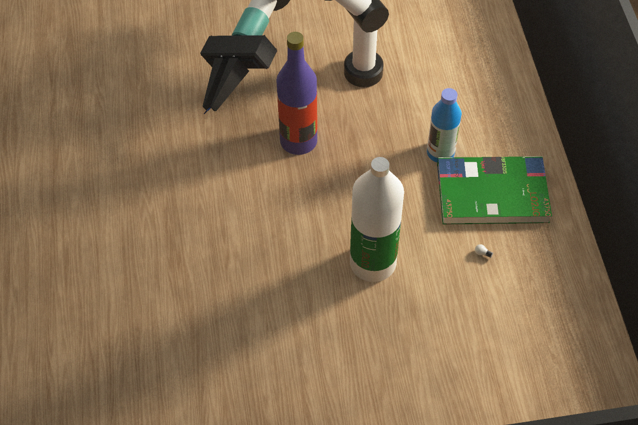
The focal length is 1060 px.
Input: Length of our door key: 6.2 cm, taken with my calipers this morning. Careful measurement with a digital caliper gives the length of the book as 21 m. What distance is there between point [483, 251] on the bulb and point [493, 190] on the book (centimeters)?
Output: That's roughly 14 cm.
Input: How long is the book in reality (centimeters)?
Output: About 21 cm, going by the photo. Is 21 m a typo?
